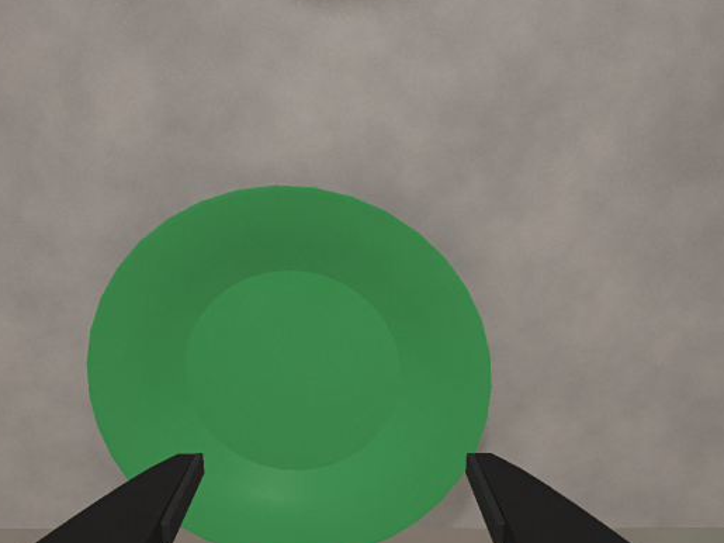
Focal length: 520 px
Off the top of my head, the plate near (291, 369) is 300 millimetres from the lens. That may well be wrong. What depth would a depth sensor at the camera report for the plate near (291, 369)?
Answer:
roughly 278 millimetres
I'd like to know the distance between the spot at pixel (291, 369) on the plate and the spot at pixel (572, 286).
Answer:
roughly 154 millimetres
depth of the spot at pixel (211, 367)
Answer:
roughly 277 millimetres
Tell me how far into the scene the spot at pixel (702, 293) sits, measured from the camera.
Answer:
roughly 277 millimetres
